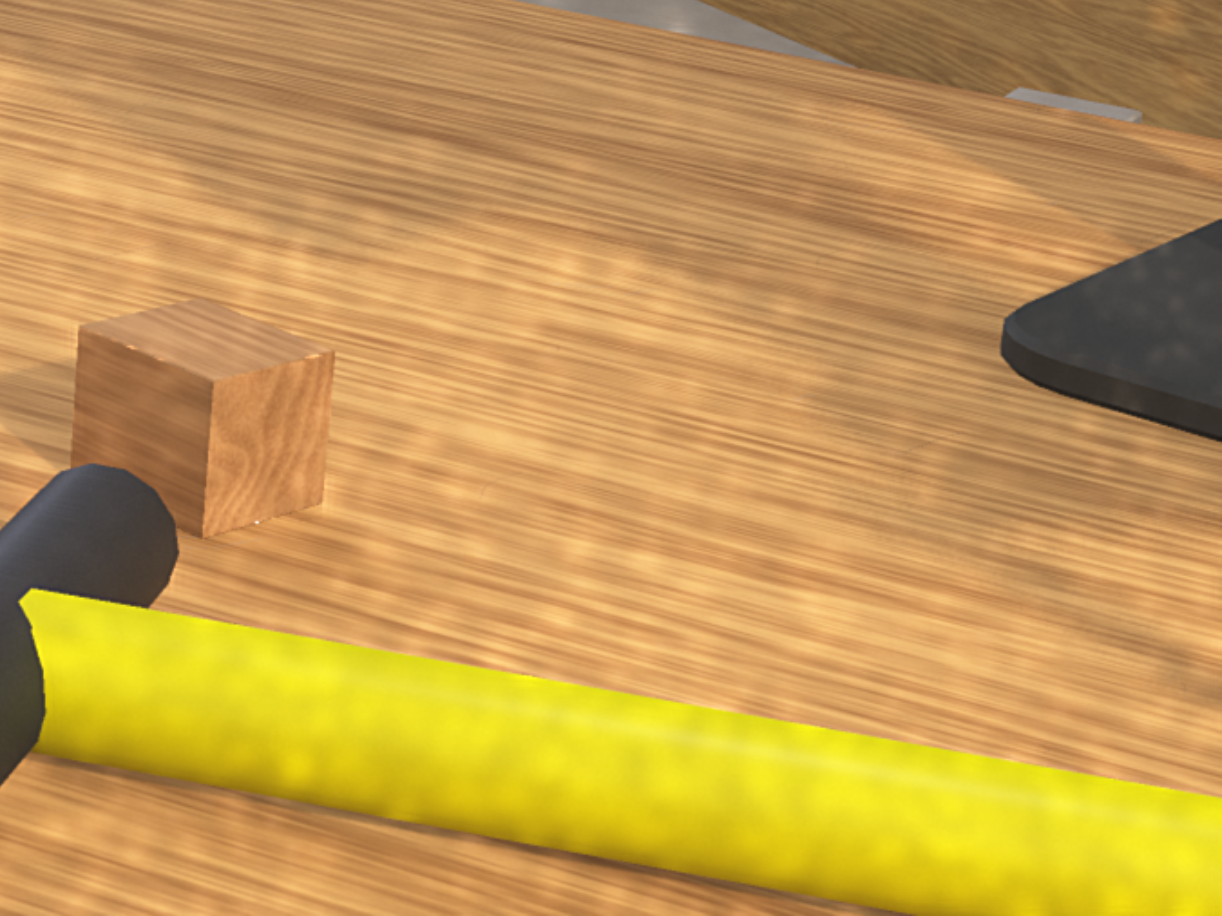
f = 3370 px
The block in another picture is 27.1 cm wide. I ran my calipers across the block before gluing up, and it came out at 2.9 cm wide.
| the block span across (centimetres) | 2.9 |
